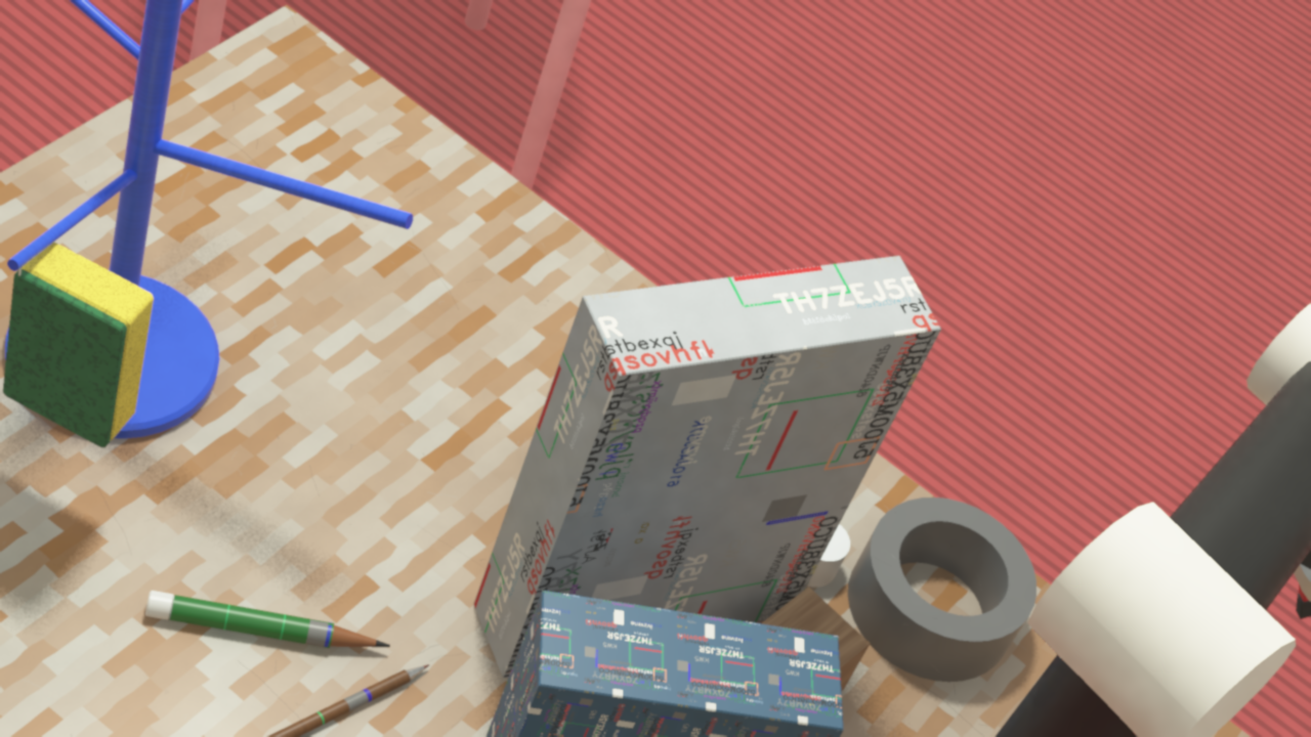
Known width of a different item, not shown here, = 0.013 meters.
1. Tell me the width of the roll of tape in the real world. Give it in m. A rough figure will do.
0.1
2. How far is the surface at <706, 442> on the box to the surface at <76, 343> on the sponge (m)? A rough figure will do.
0.4
